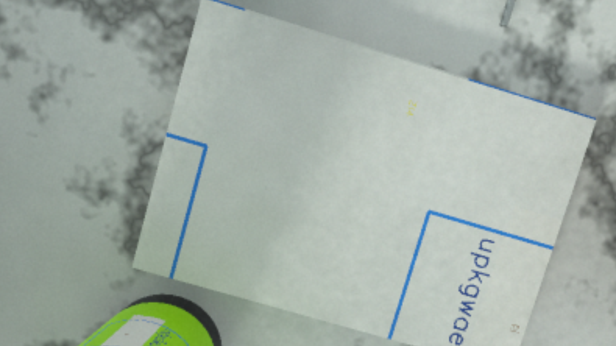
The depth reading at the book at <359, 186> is 30 cm.
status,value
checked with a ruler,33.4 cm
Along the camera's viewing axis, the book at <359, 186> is 33.4 cm out.
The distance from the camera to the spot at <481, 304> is 33.4 cm.
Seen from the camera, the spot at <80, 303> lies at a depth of 36.8 cm.
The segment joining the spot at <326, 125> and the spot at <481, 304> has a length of 12.2 cm.
